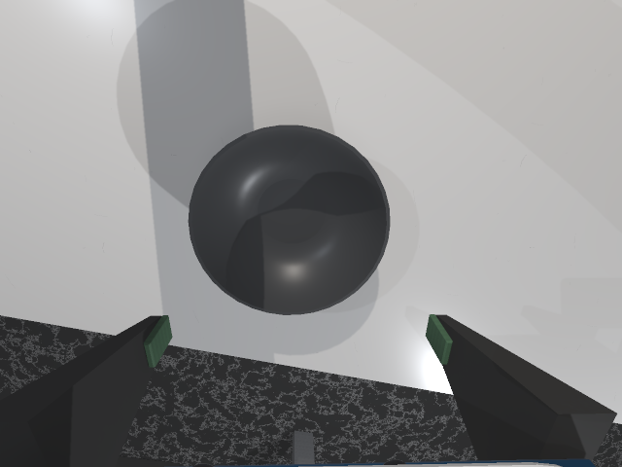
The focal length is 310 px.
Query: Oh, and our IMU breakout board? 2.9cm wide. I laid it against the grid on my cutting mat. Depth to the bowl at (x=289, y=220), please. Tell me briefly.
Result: 29.8cm.
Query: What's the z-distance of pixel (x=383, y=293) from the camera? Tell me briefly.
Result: Close to 33.7cm.
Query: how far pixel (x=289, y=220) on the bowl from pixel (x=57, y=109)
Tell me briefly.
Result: My estimate is 21.6cm.
